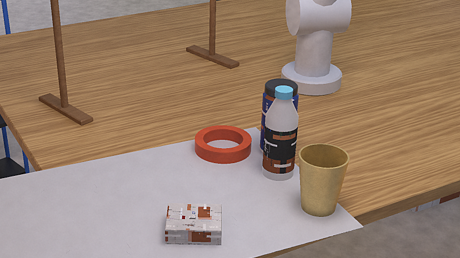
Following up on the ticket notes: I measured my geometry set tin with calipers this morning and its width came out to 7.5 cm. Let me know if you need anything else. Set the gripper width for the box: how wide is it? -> 8.5 cm
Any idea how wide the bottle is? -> 5.5 cm
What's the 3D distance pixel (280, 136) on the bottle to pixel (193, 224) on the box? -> 23.2 cm
